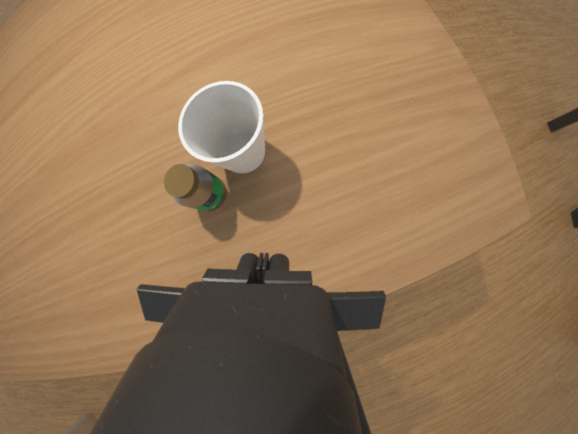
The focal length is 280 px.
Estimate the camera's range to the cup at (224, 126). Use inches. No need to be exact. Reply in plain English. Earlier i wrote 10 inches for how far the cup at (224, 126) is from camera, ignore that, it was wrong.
12 inches.
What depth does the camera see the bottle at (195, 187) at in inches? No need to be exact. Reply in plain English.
About 10 inches.
